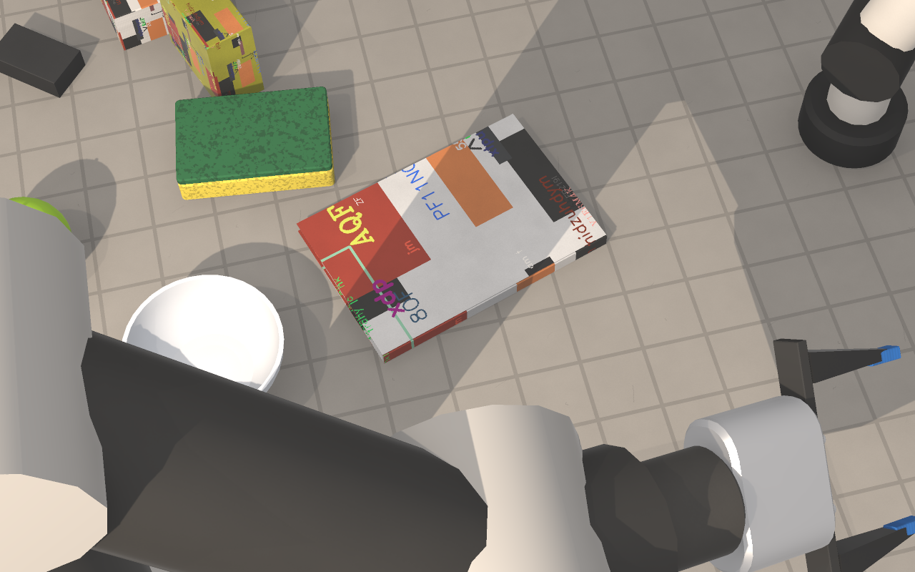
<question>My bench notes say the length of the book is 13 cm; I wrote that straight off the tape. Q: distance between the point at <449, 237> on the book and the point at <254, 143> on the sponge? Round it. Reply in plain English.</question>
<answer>It comes to 11 cm.</answer>
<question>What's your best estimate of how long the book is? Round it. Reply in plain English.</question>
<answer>13 cm, going by the figure you gave.</answer>
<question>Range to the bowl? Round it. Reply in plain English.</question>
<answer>The depth is 76 cm.</answer>
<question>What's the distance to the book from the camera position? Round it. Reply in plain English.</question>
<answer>78 cm from the camera.</answer>
